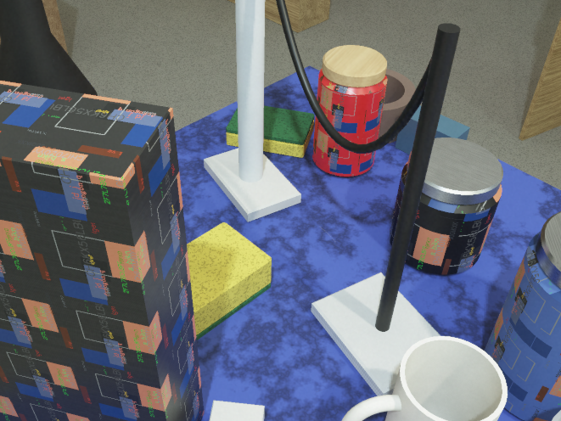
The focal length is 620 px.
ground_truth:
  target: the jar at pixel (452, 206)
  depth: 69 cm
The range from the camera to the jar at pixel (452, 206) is 69 cm.
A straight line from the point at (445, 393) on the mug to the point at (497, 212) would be 34.8 cm long.
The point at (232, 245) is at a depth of 72.1 cm.
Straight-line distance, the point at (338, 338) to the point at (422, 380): 11.7 cm.
